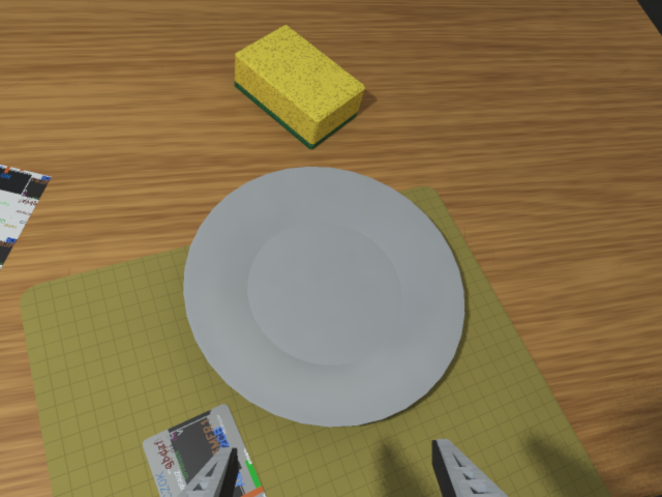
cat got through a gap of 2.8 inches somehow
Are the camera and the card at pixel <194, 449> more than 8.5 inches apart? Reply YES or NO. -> YES.
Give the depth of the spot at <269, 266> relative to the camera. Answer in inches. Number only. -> 15.4
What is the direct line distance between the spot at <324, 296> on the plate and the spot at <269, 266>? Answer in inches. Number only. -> 1.8
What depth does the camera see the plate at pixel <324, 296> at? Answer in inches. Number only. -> 15.3
